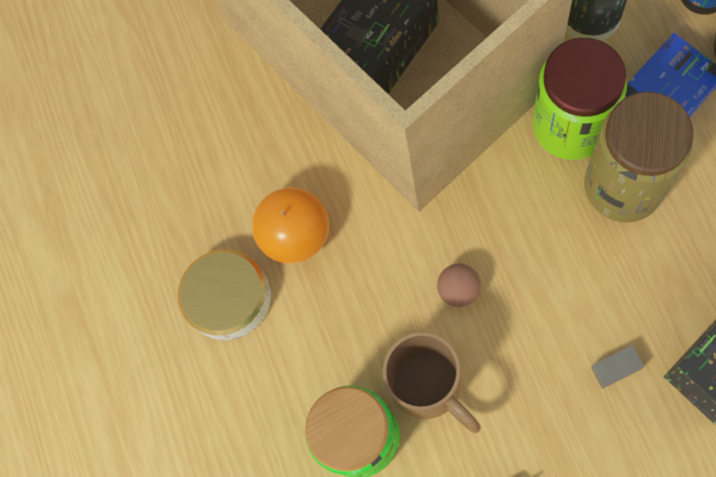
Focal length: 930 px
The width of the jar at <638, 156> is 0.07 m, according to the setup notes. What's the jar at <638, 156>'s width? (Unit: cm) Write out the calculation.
Real size ≈ 7.0 cm (your figure)
Answer: 7.0 cm
